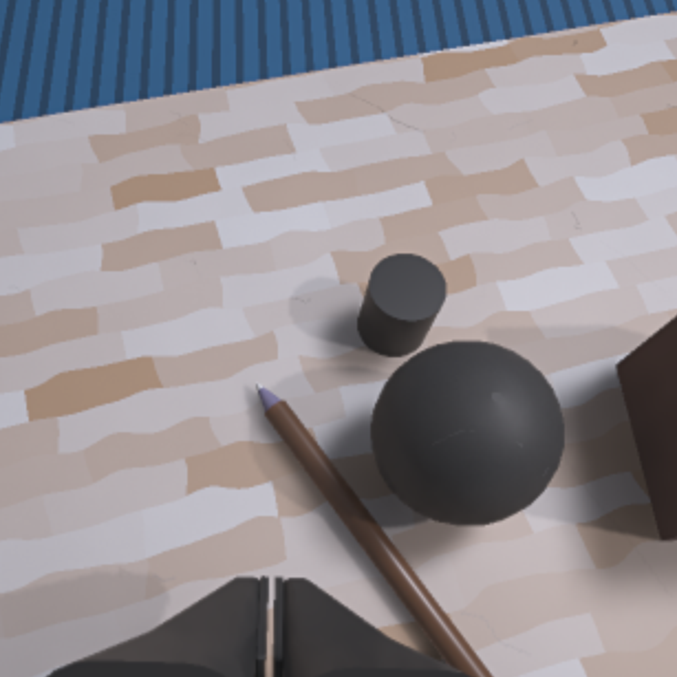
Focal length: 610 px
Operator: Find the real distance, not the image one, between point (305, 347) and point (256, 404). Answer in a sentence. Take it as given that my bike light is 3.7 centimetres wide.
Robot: The 3D distance between point (305, 347) and point (256, 404) comes to 2 centimetres.
